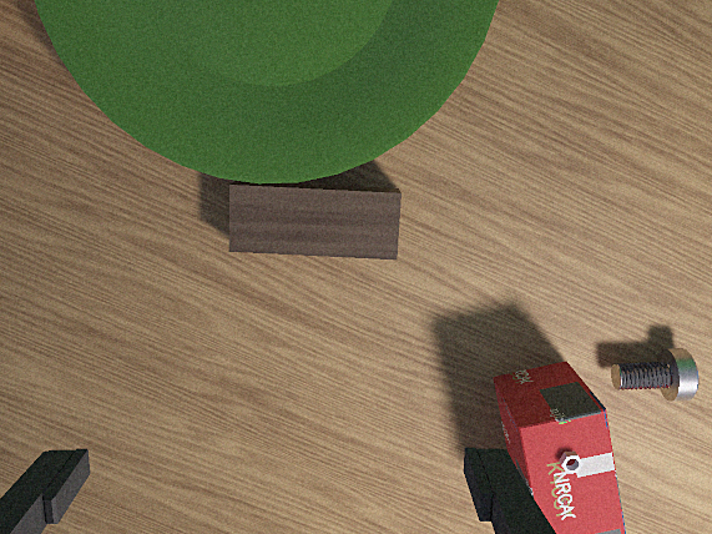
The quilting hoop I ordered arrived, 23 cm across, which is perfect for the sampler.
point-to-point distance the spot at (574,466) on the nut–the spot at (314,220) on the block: 19 cm
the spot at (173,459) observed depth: 43 cm
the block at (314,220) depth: 37 cm
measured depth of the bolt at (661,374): 39 cm
